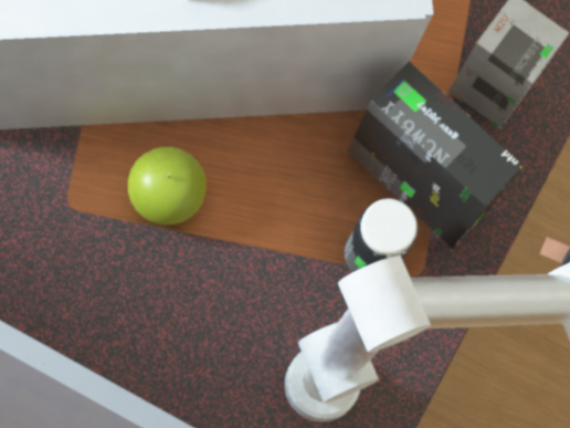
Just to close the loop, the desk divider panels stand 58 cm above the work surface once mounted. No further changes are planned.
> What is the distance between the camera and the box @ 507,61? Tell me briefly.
The box @ 507,61 sits about 226 cm away.
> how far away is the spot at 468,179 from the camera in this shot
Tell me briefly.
The camera is 221 cm from the spot at 468,179.
